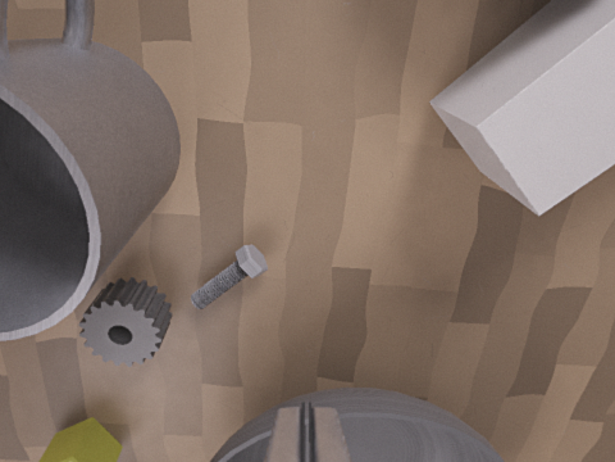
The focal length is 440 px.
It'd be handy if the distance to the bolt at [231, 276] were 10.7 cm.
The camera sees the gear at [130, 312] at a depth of 21.4 cm.
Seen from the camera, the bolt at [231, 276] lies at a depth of 22 cm.
